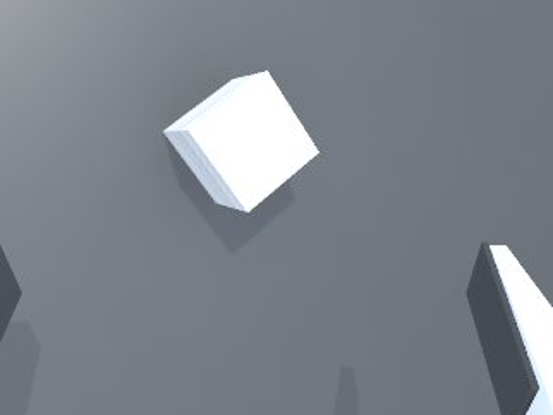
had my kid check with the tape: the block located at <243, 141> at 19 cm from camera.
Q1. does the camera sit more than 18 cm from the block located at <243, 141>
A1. Yes

